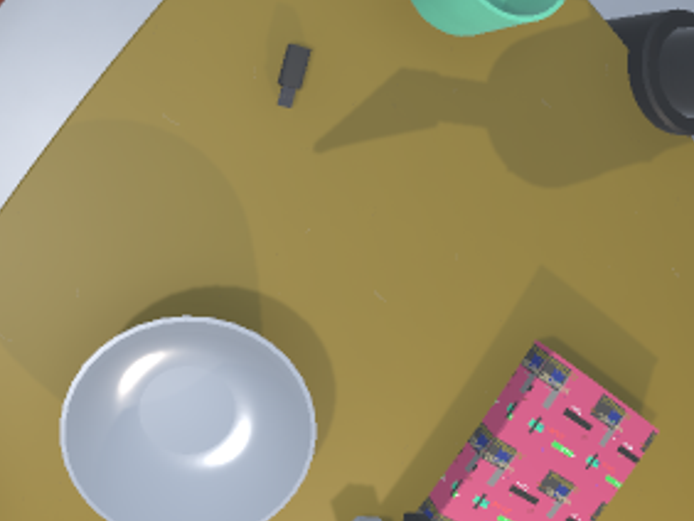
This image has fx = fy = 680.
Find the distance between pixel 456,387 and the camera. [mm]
468mm.

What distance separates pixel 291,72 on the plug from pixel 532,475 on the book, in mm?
320mm.

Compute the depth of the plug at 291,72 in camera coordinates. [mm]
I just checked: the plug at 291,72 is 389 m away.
I think there's been a mix-up: it looks like 389mm, not 389 m.

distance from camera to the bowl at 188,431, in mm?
424mm.

